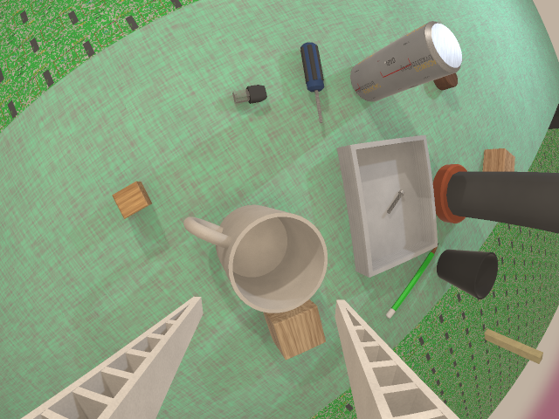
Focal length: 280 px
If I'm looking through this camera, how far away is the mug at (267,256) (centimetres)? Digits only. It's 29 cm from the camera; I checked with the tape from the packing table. 29
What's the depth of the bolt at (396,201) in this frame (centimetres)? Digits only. 33.4
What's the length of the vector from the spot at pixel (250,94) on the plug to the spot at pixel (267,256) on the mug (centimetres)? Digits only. 16.4
